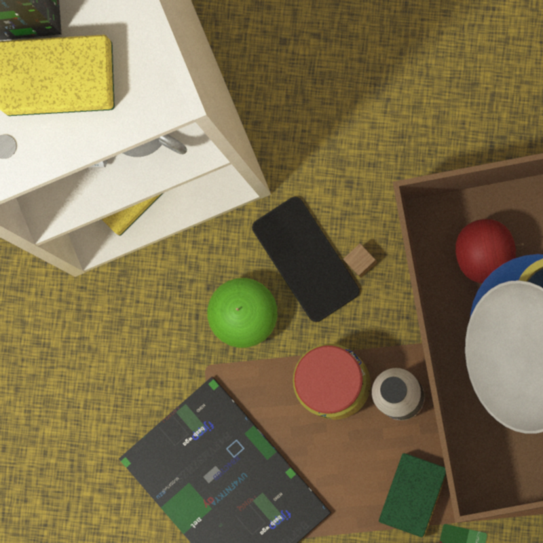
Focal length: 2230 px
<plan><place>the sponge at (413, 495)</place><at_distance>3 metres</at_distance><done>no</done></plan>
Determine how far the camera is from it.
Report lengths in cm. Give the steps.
True size ≈ 8.5 cm
Opposite edges: (401, 529), (425, 461)
Apparent size = √((425 − 401)² + (529 − 461)²) = 72 px
Distance = focal length × true size ÷ apparent size = 2230 × 8.5 ÷ 72 = 263.3 cm
